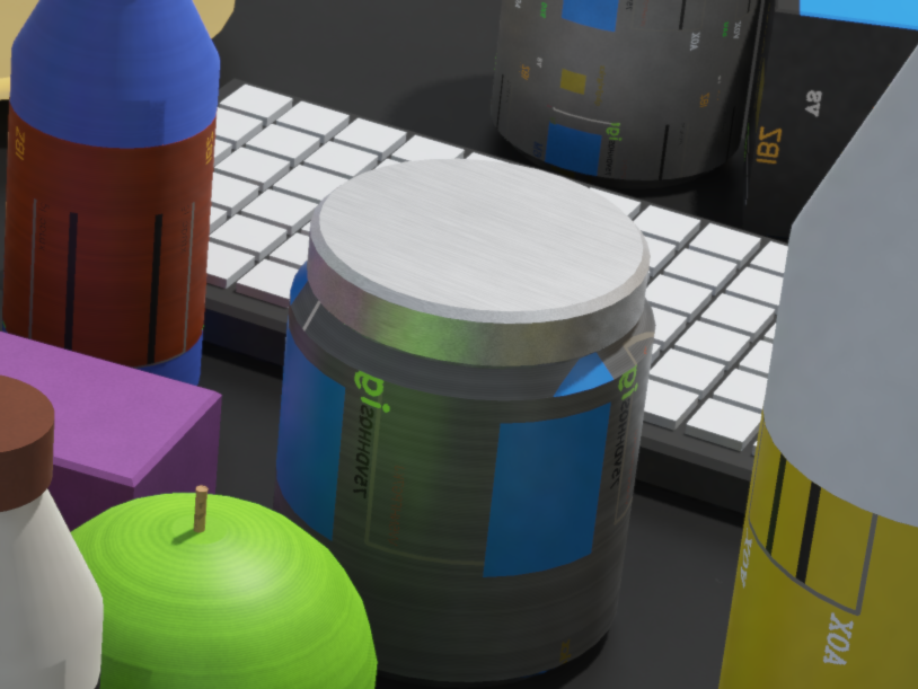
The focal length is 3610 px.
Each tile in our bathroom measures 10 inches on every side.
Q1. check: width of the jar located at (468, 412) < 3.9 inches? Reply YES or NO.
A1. YES

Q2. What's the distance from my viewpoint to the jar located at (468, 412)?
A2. Approximately 32 inches

